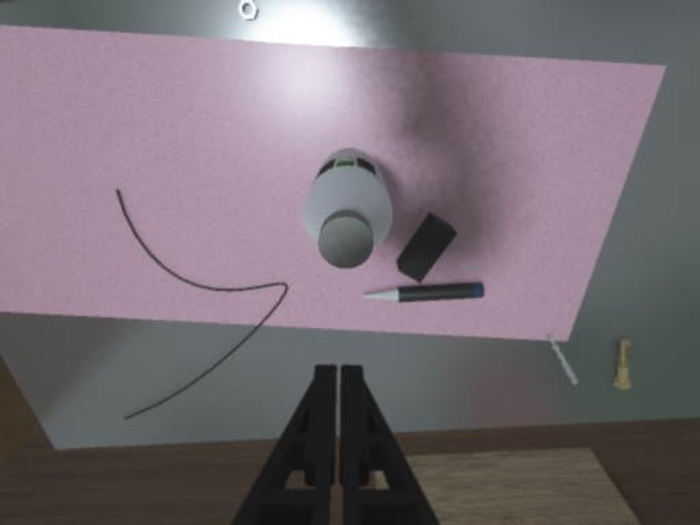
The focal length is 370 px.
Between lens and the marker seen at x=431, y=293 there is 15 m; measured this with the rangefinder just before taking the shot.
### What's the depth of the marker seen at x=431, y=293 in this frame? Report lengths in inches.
15 m can't be right. It looks like about 14.9 inches.

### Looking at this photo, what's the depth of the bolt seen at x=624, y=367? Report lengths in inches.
Approximately 16.6 inches.

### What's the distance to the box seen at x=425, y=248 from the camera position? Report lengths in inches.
Approximately 13.6 inches.

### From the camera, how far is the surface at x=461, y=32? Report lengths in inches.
Approximately 11.8 inches.

